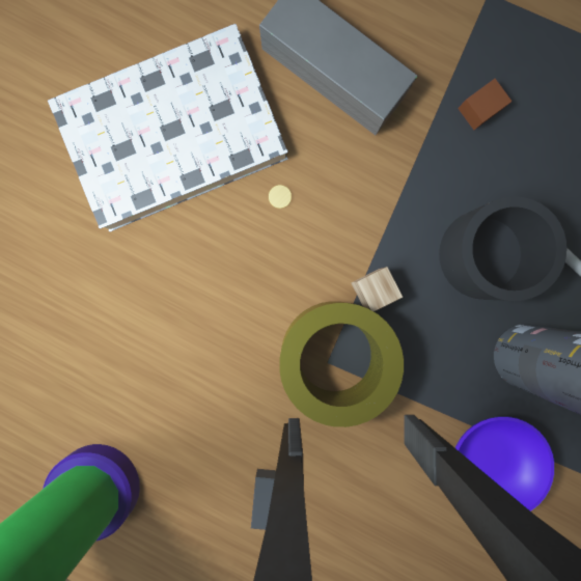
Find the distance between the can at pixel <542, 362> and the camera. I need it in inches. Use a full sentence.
Seen from the camera, the can at pixel <542, 362> lies at a depth of 11.2 in.
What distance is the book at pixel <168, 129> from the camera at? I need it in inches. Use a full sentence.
The distance between the lens and the book at pixel <168, 129> is 13.4 in.
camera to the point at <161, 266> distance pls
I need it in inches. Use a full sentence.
The depth of the point at <161, 266> is 14.1 in.
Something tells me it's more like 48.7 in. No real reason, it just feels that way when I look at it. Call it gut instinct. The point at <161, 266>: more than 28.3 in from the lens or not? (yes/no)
No
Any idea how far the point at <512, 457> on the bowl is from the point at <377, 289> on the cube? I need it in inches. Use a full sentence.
The direct distance between the point at <512, 457> on the bowl and the point at <377, 289> on the cube works out to 9 in.
